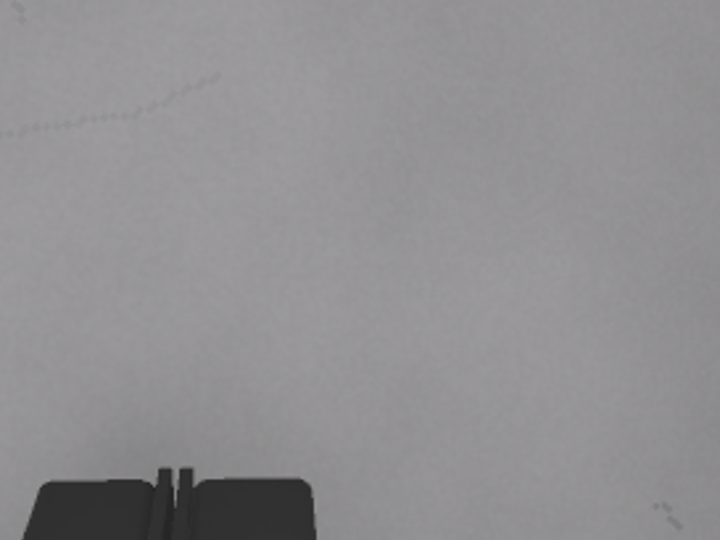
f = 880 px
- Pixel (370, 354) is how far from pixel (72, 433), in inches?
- about 1.2 in
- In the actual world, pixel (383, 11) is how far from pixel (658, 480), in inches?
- about 2.3 in
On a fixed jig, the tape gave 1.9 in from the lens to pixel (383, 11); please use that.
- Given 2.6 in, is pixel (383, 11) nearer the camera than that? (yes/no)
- yes
